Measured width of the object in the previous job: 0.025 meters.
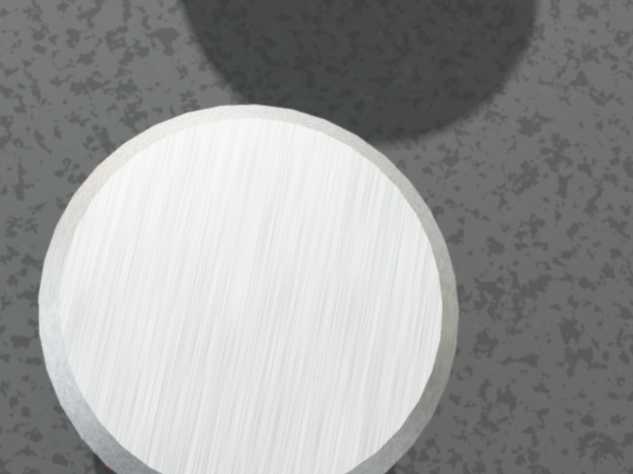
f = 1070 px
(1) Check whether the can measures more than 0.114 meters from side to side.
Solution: No
